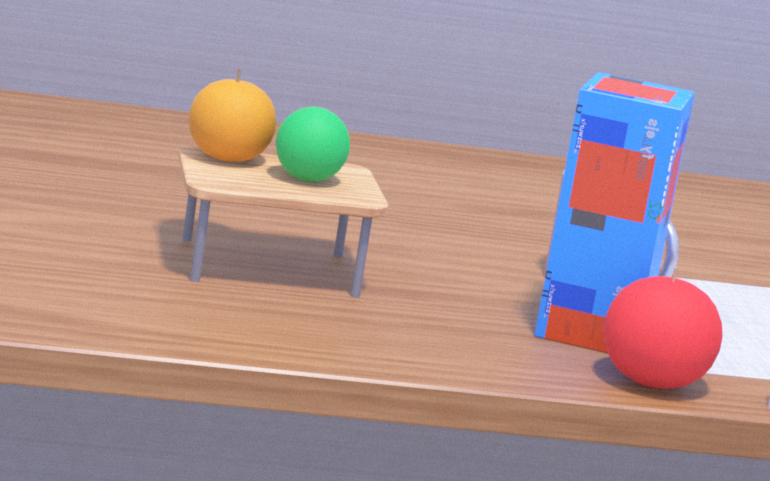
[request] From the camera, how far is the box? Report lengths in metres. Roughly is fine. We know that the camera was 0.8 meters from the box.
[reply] 0.8
